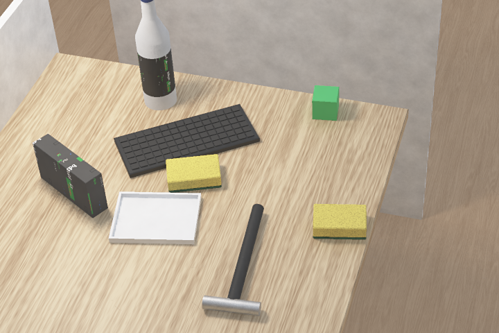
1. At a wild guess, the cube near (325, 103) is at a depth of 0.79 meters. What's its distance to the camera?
2.44 meters
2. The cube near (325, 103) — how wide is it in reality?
0.06 meters
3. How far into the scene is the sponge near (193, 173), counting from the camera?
2.31 meters
